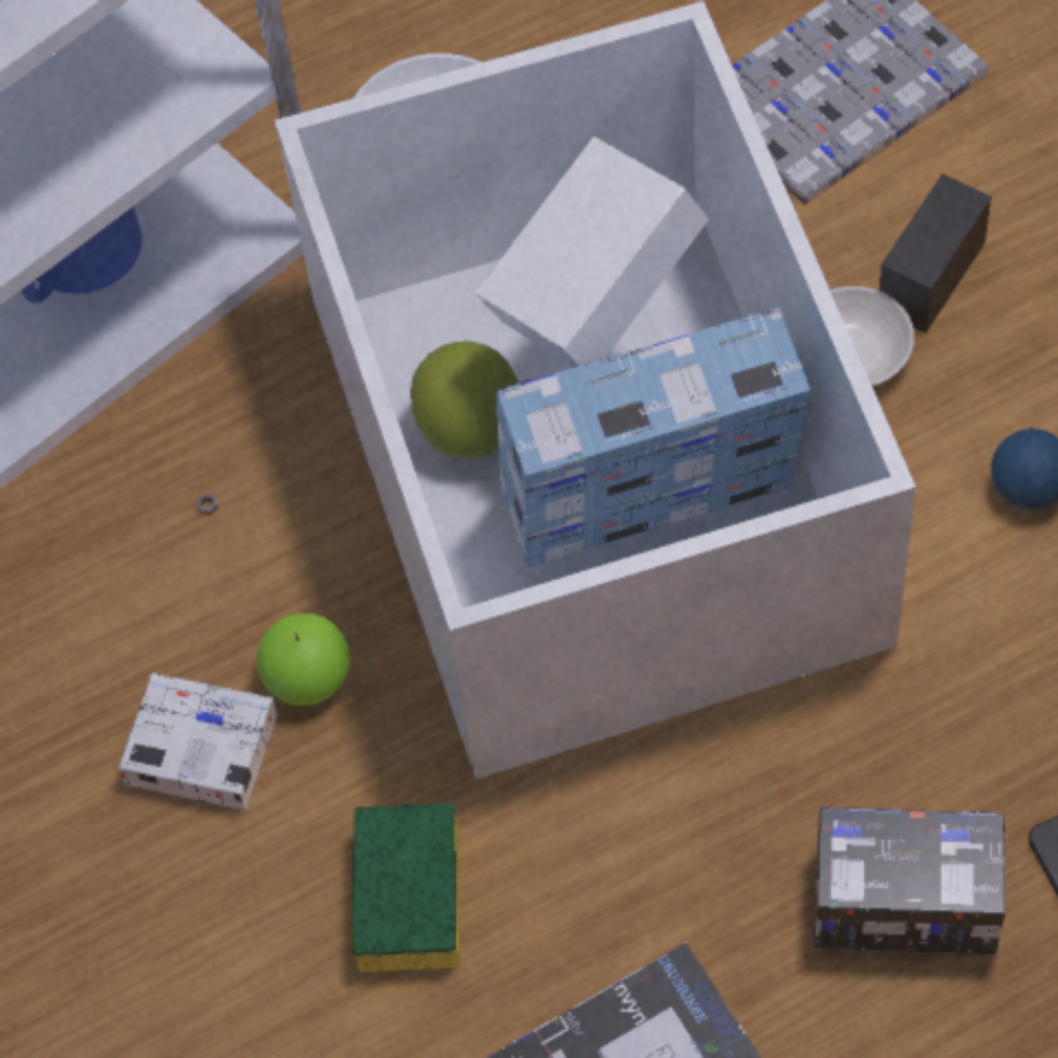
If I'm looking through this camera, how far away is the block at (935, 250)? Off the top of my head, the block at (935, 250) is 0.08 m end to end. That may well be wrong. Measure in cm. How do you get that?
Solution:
True size ≈ 9.9 cm
Opposite edges: (899, 304), (975, 191)
Apparent size = sqrt((975 - 899)^2 + (304 - 191)^2) = 136 px
Focal length ≈ 3050 px
Depth = focal length * true size / apparent size = 3050 * 9.9 / 136 = 222.0 cm
